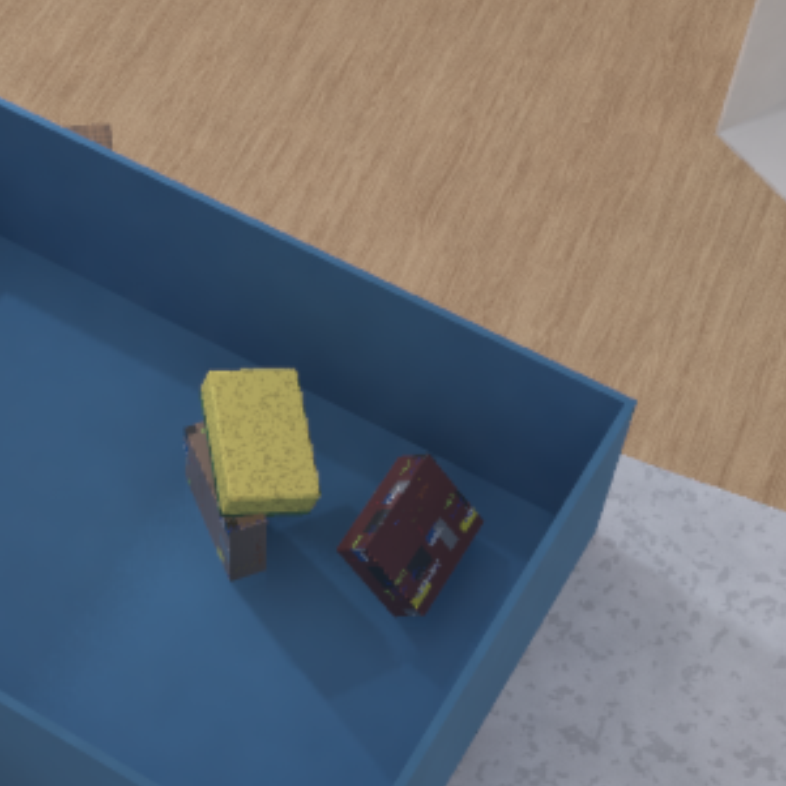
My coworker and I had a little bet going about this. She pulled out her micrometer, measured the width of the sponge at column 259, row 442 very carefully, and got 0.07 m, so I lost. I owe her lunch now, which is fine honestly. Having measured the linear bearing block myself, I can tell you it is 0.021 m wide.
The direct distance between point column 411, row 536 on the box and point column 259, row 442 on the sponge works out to 0.12 m.
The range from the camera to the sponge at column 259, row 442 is 1.23 m.
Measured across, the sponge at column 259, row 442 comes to 0.07 m.
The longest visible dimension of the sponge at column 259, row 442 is 0.1 m.
